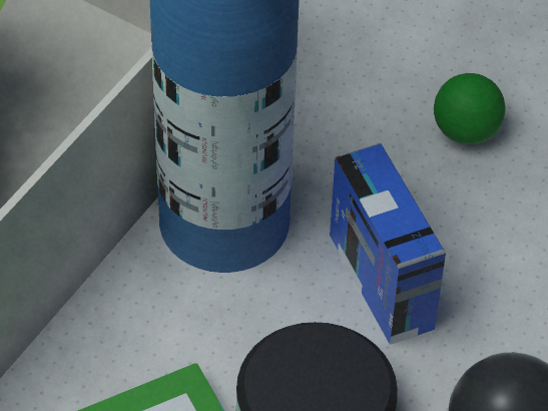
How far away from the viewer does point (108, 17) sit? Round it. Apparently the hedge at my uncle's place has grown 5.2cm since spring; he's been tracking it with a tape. The camera is separated from point (108, 17) by 123cm.
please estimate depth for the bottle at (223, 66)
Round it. In camera coordinates, the bottle at (223, 66) has a depth of 98cm.
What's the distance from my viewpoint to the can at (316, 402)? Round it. The camera is separated from the can at (316, 402) by 102cm.
